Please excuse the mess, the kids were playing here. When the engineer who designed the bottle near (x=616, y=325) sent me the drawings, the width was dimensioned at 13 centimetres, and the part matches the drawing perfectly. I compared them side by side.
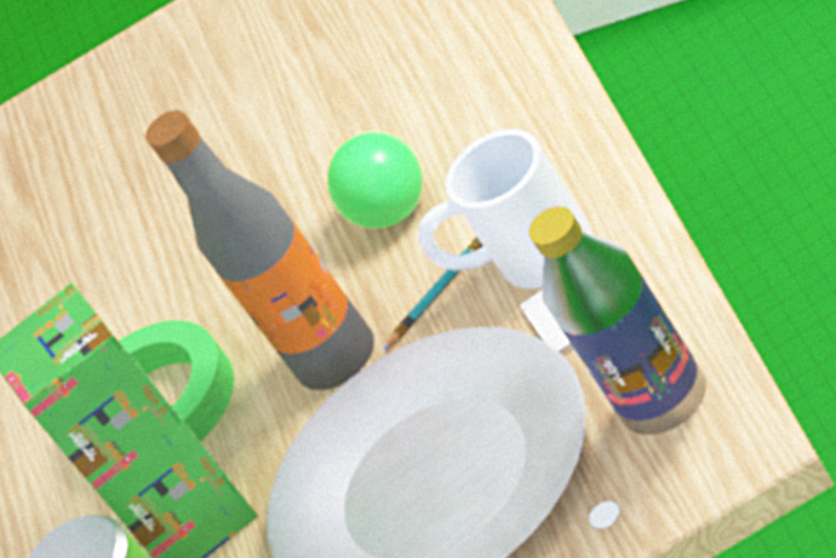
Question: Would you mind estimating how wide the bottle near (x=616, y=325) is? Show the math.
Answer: Actual span ~ 13.0 cm (from the question)
There's nothing to calculate: the width is 13.0 cm.
